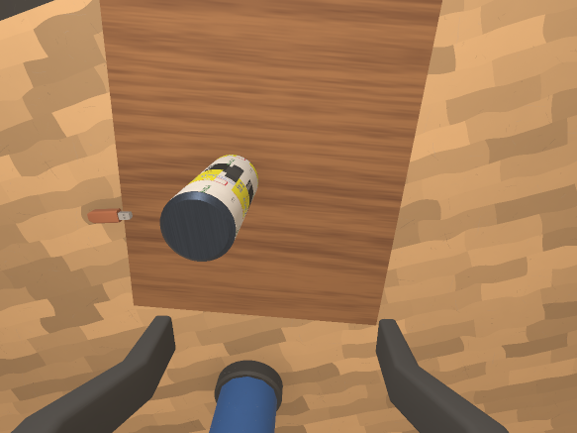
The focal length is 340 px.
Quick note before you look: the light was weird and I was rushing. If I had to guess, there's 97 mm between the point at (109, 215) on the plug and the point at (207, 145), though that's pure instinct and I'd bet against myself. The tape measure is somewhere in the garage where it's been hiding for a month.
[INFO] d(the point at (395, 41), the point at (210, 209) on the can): 228 mm.
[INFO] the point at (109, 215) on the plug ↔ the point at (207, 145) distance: 133 mm.
